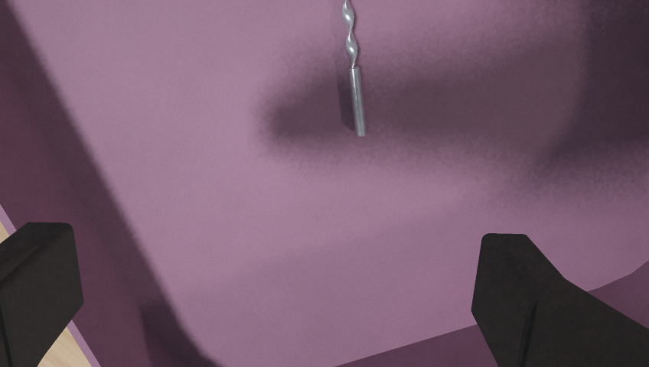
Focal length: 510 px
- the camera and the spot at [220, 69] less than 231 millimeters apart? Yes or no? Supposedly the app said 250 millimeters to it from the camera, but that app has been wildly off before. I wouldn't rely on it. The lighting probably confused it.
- yes
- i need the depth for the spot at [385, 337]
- Maybe 233 millimeters.
